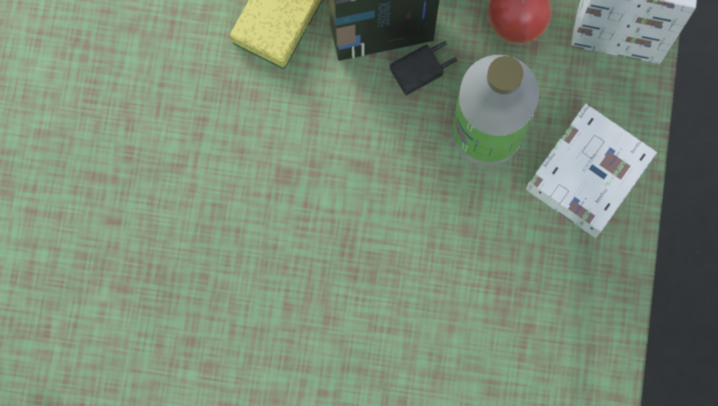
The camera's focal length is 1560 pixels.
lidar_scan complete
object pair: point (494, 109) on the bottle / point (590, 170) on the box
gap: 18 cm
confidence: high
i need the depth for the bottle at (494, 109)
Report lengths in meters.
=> 1.51
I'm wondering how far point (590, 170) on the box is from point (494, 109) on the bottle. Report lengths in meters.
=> 0.18
